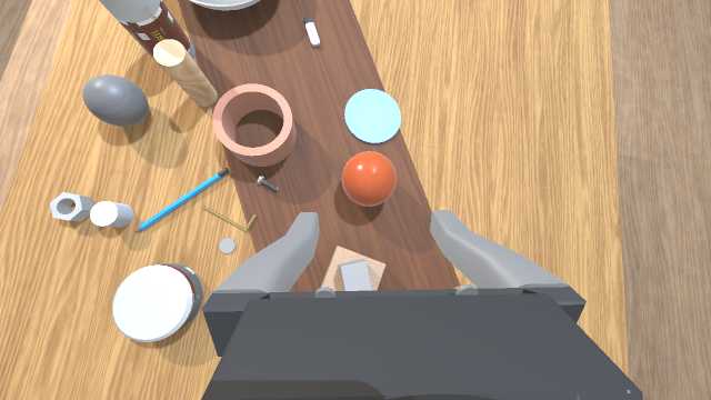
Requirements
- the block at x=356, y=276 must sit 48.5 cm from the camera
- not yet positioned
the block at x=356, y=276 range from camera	29.5 cm
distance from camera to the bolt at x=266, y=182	35.4 cm
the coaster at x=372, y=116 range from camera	39.3 cm
